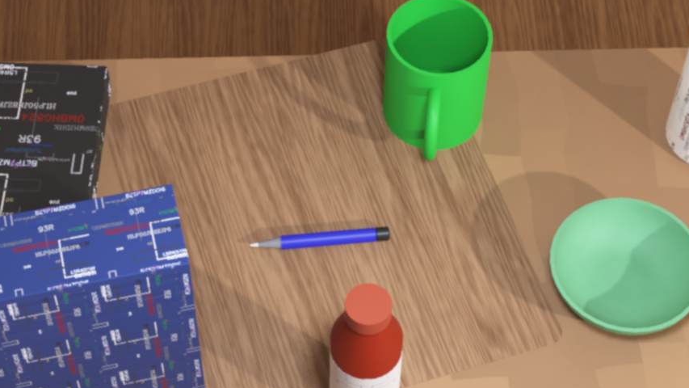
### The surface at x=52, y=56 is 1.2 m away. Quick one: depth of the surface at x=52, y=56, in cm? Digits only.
120

